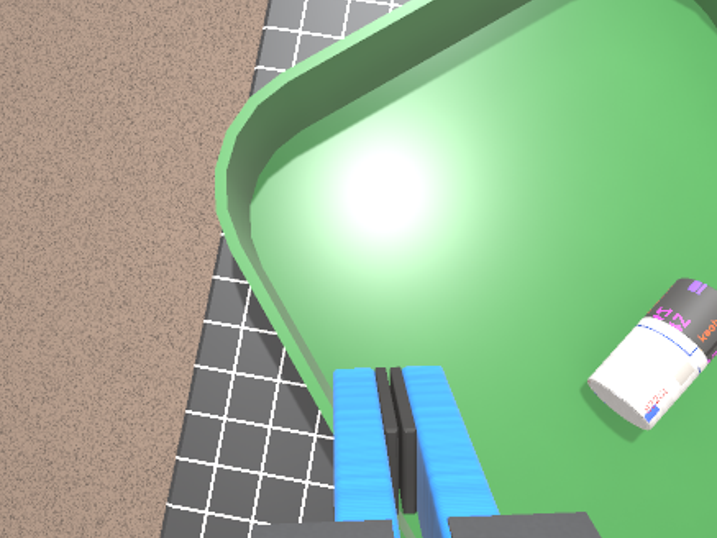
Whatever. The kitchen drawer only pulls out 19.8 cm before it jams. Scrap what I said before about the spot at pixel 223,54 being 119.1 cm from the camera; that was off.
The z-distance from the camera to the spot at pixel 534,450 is 24.5 cm.
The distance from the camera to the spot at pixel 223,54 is 112.4 cm.
